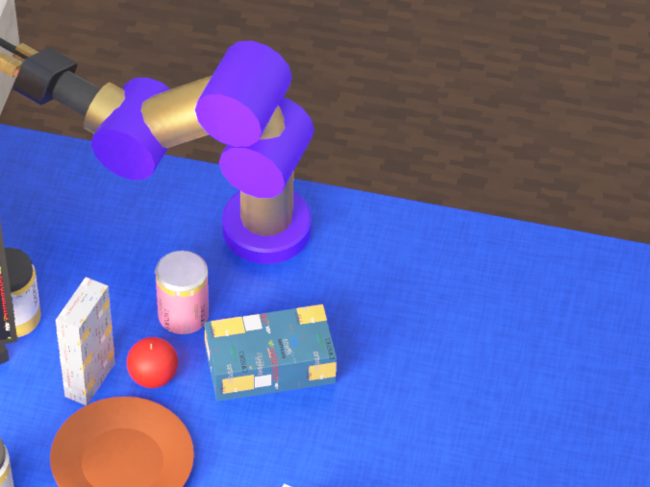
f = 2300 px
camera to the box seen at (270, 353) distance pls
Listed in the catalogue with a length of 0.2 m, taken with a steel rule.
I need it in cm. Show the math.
Real size = 20.0 cm (from the question)
Edges: (209, 362), (332, 343)
Size in pixels = √((332 - 209)² + (362 - 343)²) = 124 px
Depth = focal length · real size / size in pixels = 2300 · 20.0 / 124 = 371.0 cm
